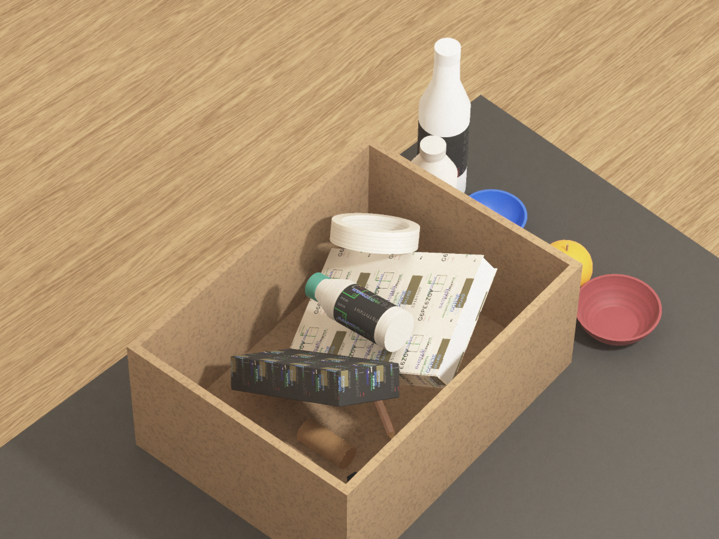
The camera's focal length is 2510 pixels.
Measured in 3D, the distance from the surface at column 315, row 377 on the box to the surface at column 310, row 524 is 16 cm.
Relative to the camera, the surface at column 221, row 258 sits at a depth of 413 cm.
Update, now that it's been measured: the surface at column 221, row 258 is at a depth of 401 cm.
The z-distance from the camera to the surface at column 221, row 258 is 401 cm.
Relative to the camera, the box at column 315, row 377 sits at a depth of 256 cm.
